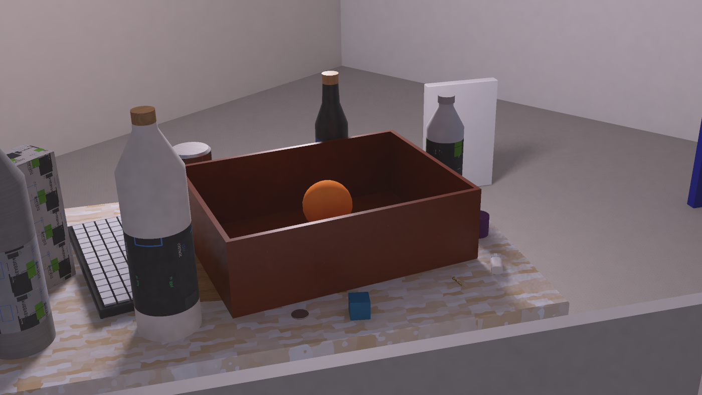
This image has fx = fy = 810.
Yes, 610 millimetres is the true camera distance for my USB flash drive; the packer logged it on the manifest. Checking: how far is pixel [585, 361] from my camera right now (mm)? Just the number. 844
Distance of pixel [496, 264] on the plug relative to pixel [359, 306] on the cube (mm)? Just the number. 245
